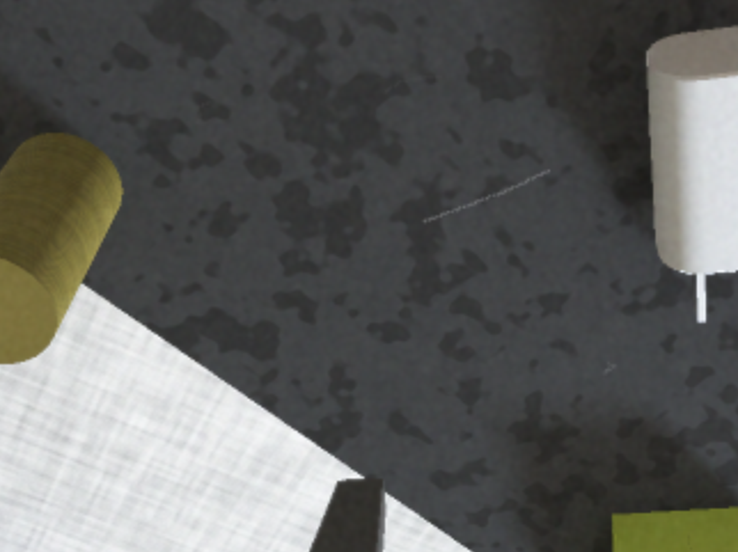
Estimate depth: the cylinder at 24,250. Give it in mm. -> 190 mm
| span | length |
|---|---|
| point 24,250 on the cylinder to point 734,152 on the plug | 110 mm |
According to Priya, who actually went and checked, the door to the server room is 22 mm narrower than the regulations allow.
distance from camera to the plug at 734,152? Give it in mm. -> 181 mm
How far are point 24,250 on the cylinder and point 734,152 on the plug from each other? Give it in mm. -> 110 mm
